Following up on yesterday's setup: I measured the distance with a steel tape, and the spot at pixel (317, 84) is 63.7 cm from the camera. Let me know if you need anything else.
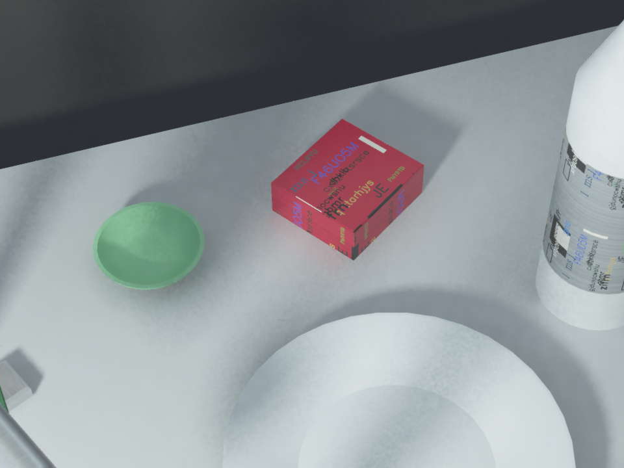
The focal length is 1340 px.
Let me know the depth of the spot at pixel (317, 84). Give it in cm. 63.7 cm
